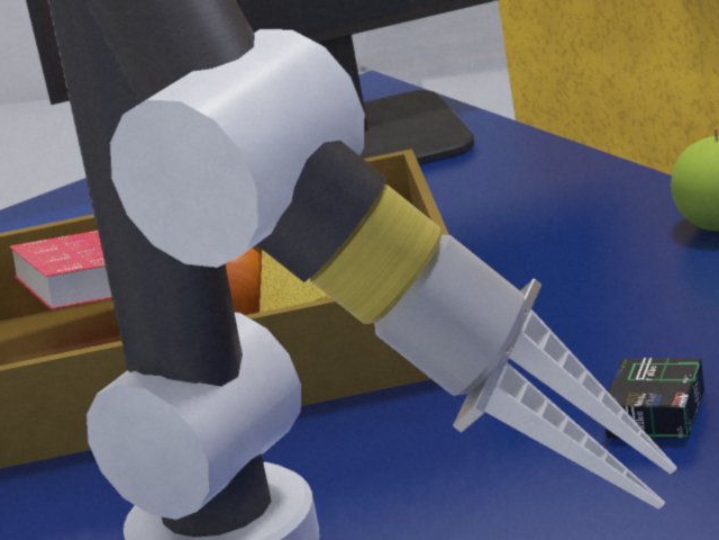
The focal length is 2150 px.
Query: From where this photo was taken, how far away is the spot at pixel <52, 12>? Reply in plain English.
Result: Estimated at 47.3 inches.
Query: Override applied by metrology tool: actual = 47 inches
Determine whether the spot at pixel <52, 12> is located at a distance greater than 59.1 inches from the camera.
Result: No
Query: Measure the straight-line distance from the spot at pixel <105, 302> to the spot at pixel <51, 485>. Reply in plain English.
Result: It comes to 11.4 inches.
